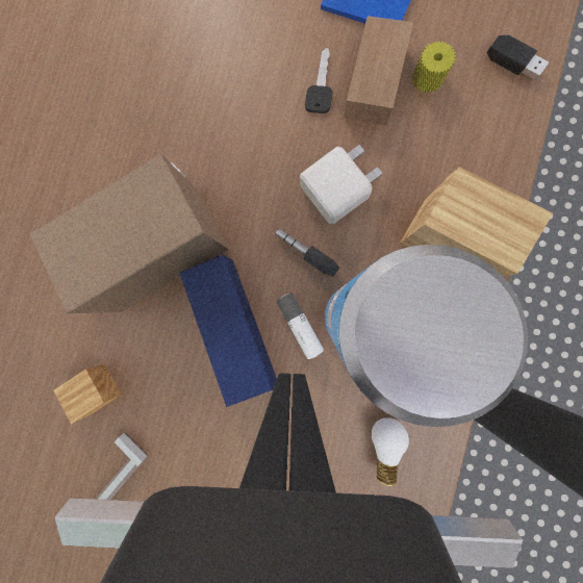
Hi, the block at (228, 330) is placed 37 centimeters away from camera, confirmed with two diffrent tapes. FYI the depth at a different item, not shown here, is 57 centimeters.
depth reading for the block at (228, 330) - 37 centimeters
